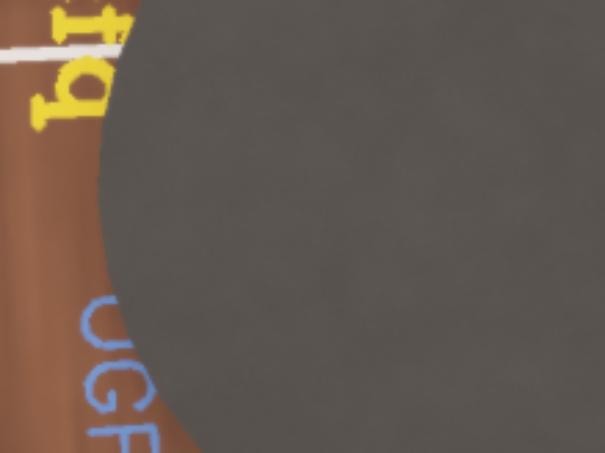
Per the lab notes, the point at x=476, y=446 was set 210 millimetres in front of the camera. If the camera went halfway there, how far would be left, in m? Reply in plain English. That would be 0.105 m.
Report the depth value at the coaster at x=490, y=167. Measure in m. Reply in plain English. It's 0.208 m away.
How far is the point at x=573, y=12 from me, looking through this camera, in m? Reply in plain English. The camera is 0.208 m from the point at x=573, y=12.
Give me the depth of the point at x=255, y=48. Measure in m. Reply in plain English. The depth is 0.203 m.
